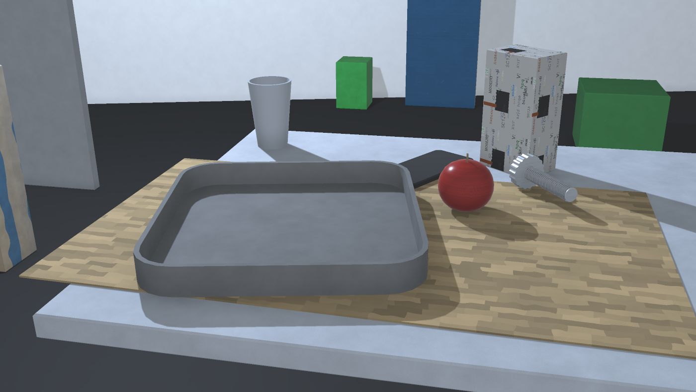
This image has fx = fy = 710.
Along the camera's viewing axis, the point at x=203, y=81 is 428 centimeters out.
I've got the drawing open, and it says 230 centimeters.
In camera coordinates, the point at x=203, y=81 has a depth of 230 centimeters.
